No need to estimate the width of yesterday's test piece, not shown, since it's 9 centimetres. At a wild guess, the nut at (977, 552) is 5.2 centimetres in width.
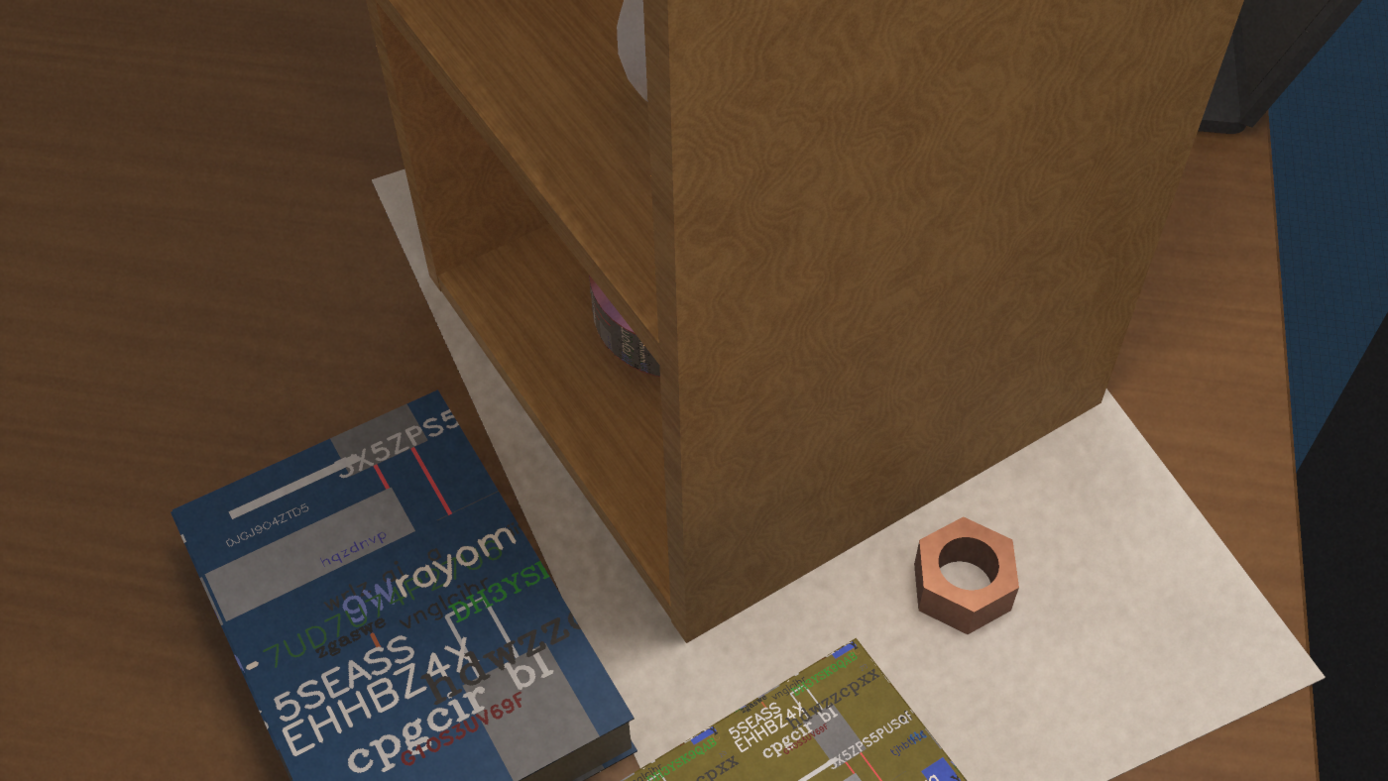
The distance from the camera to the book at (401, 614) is 60.8 centimetres.
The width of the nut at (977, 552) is 4.3 centimetres.
